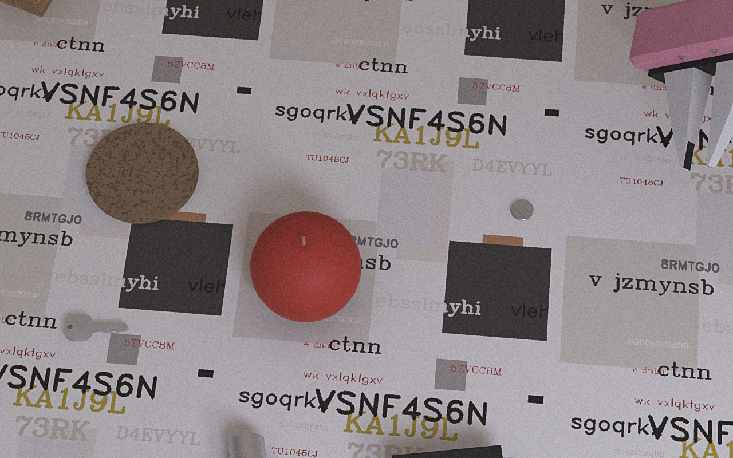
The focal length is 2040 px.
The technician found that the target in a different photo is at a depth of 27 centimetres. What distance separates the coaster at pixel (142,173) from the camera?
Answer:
approx. 160 centimetres
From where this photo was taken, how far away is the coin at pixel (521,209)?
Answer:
approx. 158 centimetres
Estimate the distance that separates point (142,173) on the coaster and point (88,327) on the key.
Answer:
approx. 14 centimetres
